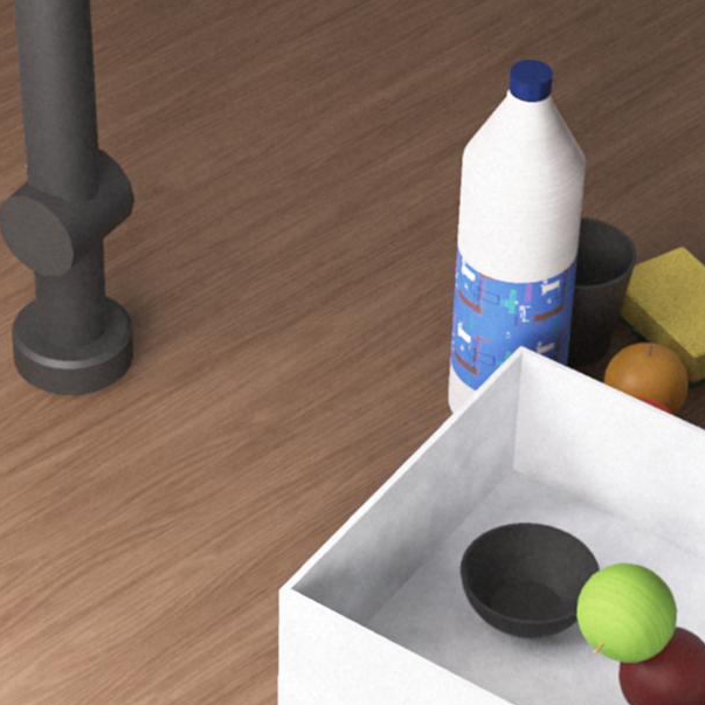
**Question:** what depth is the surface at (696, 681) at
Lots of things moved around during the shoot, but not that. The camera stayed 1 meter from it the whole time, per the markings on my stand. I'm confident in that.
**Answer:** 1 meter

